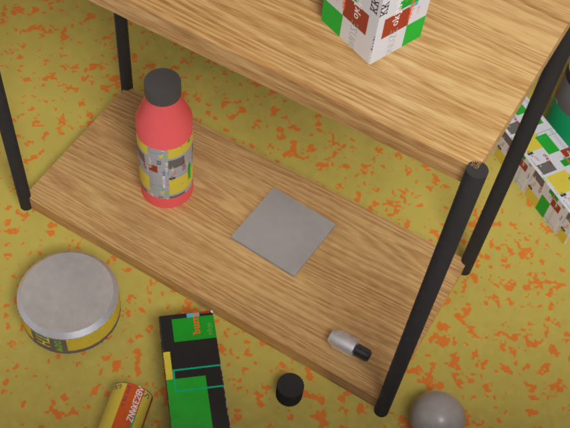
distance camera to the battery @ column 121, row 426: 730 mm
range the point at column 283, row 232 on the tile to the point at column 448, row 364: 181 mm
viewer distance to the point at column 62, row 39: 998 mm
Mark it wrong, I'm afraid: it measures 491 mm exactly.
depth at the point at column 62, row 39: 491 mm
